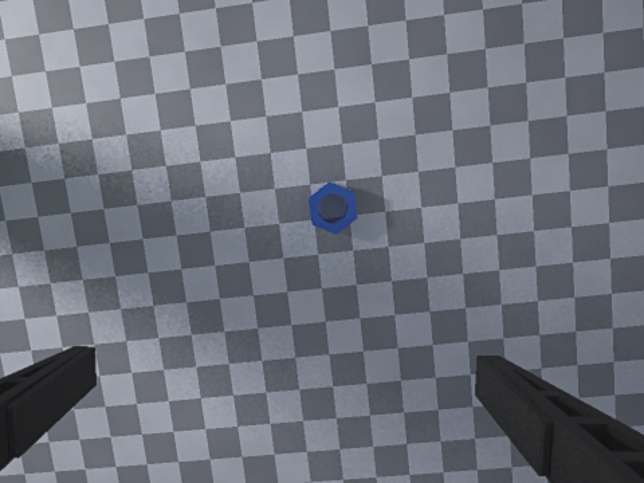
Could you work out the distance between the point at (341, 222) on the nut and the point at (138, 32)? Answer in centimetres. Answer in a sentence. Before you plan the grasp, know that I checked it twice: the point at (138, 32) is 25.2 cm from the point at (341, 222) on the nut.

I get 25.2 cm.

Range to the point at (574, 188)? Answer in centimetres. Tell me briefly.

46.9 cm.

